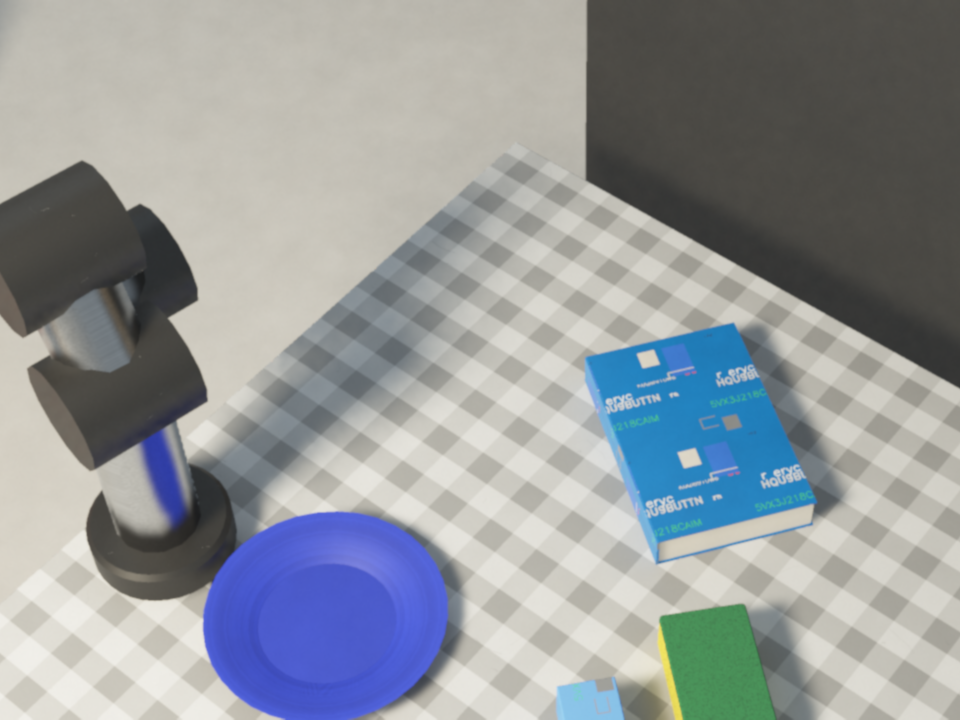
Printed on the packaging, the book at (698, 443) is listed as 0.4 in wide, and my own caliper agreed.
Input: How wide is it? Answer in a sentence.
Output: I think there's been a mix-up: it looks like 0.4 ft, not 0.4 in.
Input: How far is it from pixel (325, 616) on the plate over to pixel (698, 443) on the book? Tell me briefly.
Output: 1 ft
